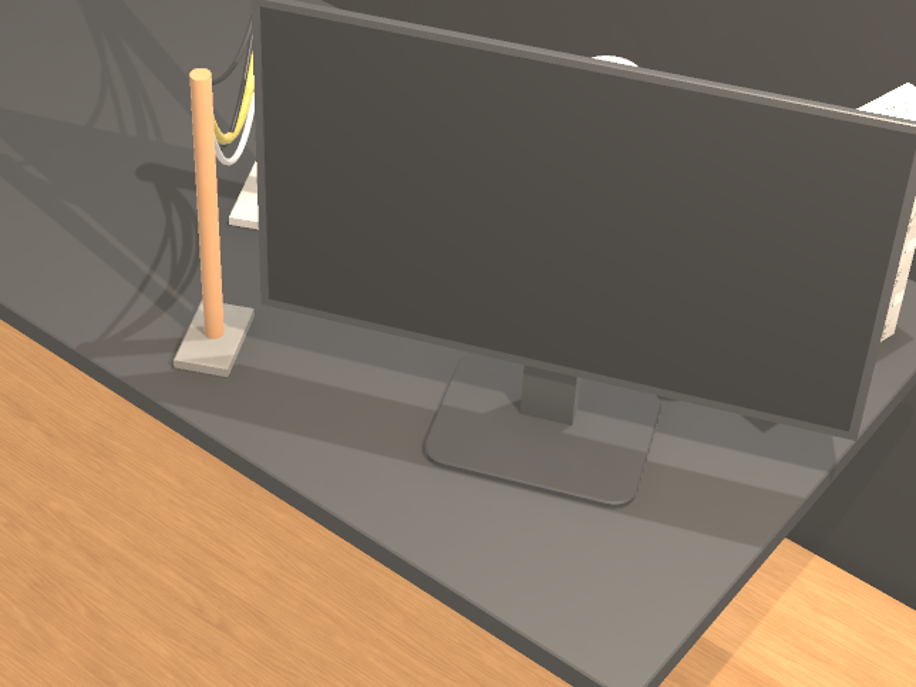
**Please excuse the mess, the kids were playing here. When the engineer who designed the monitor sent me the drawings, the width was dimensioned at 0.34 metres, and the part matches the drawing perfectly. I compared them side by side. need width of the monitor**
0.34 metres

